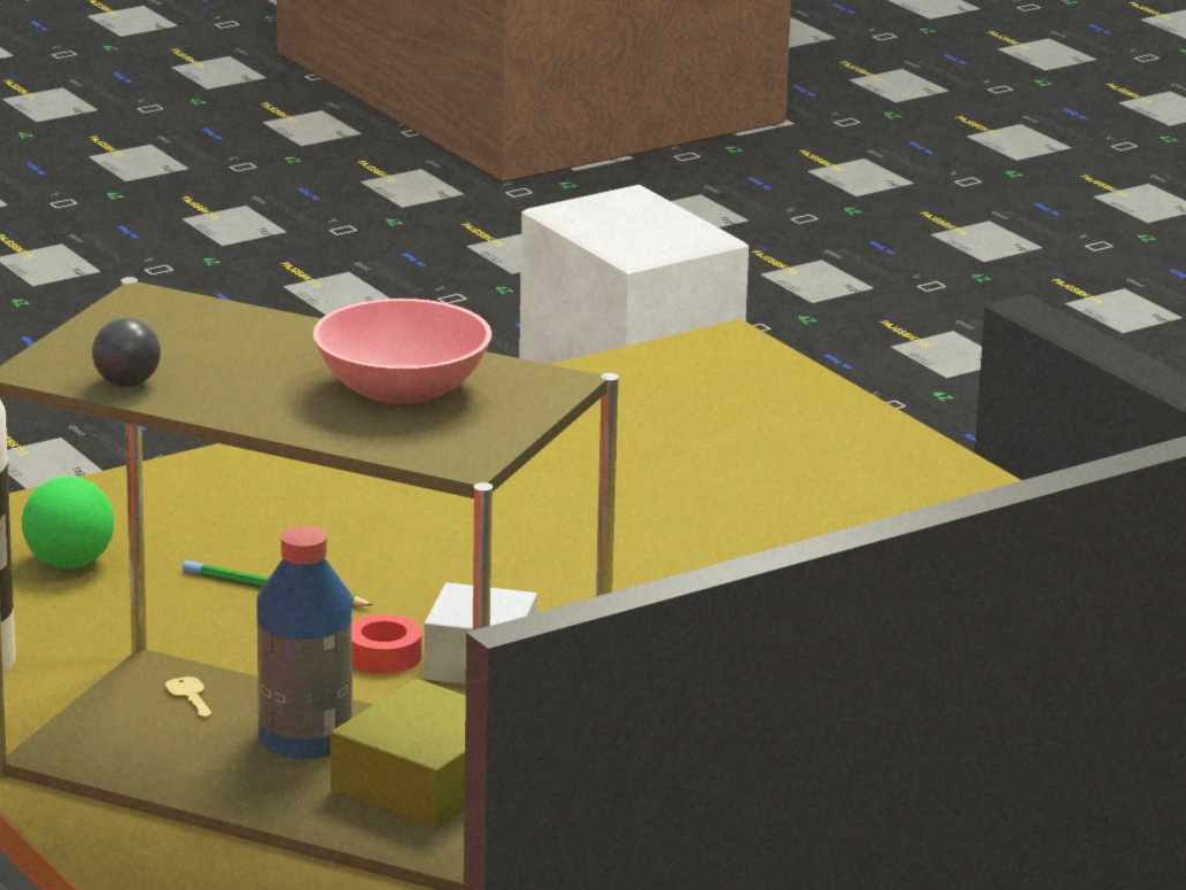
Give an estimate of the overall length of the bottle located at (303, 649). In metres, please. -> 0.16
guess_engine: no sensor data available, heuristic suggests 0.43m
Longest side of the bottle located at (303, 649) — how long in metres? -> 0.16
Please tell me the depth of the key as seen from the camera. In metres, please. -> 2.69
